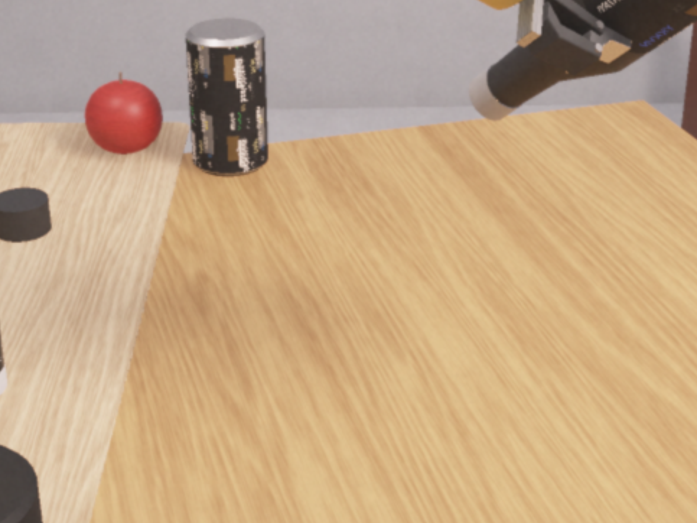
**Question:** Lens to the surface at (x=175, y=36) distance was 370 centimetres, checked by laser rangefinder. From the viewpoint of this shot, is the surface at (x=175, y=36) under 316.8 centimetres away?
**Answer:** No.

